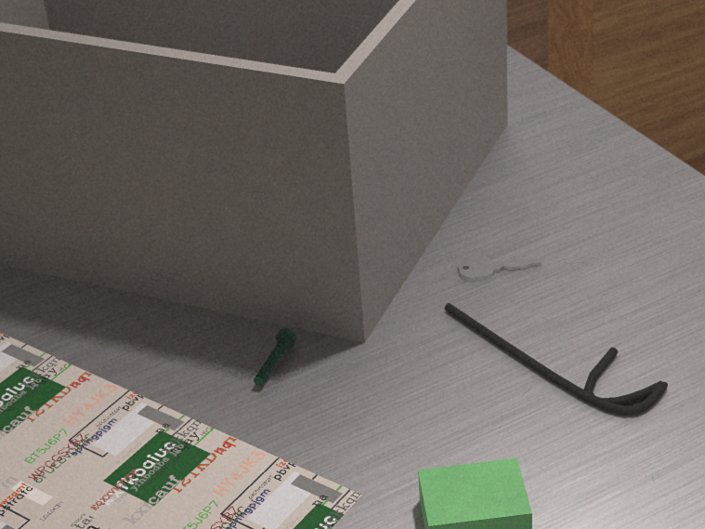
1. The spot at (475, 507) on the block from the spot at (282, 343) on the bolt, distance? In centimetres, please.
18.3 cm
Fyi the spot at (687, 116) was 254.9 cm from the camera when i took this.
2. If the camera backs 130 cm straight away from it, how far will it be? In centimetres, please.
384.9 cm
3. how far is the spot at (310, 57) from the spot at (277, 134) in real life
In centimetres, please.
28.9 cm
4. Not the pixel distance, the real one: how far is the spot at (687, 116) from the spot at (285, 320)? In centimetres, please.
181.1 cm
